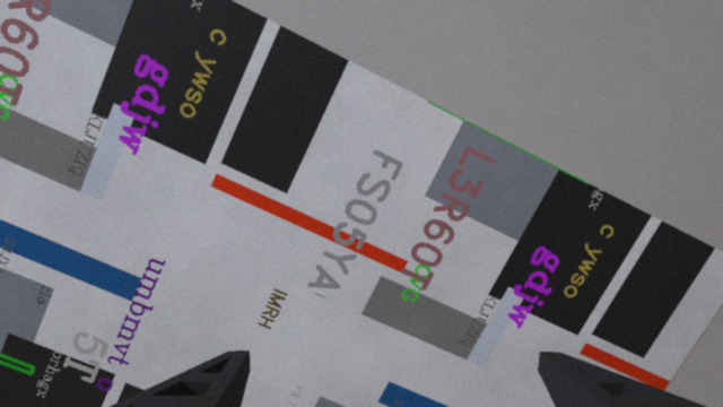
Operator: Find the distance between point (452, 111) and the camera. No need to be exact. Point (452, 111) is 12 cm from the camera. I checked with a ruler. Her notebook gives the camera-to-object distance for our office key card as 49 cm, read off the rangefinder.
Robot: 12 cm.
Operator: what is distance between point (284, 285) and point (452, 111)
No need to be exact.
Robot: About 6 cm.
